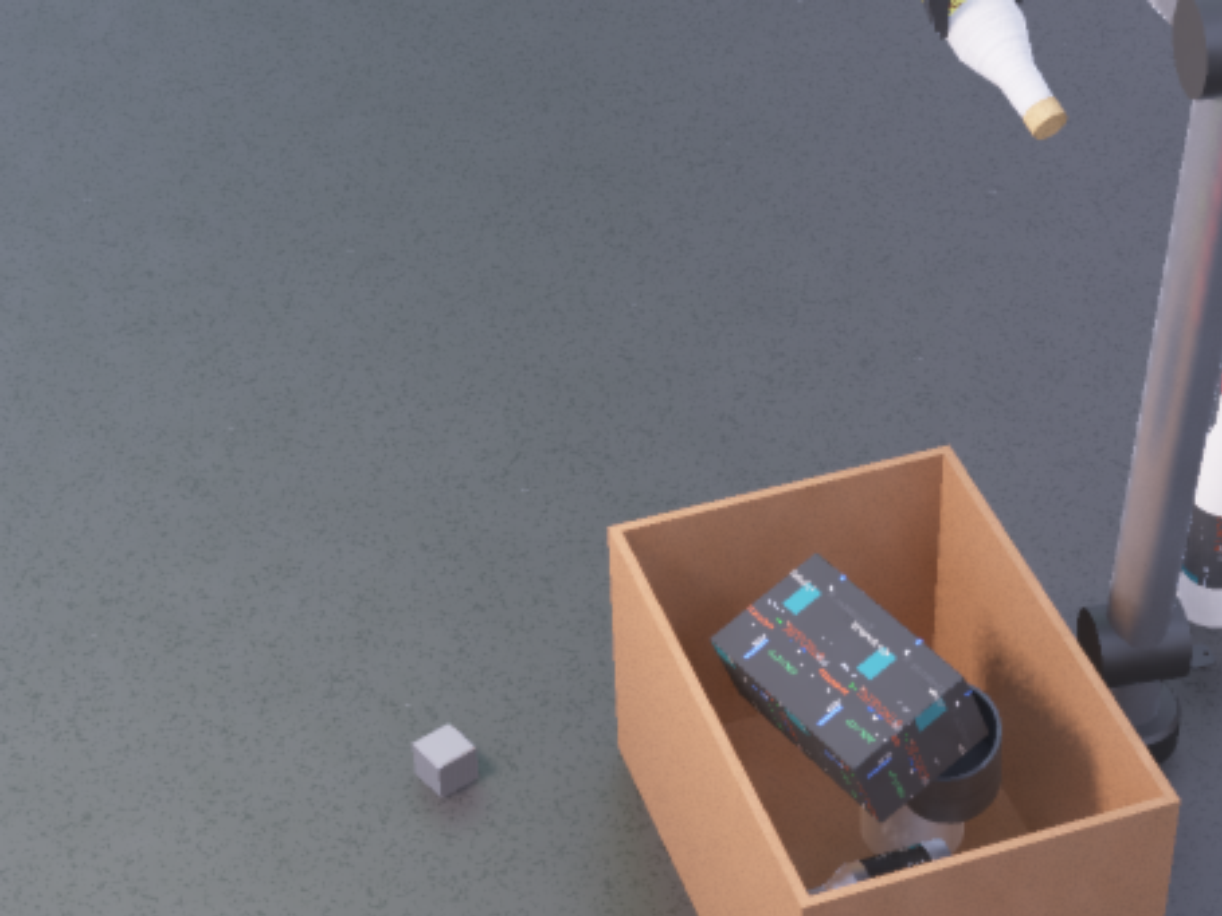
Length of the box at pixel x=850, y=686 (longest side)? 0.18 m.
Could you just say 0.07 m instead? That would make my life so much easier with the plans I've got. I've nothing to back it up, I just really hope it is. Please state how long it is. Probably 0.18 m.
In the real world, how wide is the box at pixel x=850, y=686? Just about 0.11 m.
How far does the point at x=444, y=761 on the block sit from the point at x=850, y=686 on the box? Estimated: 0.36 m.
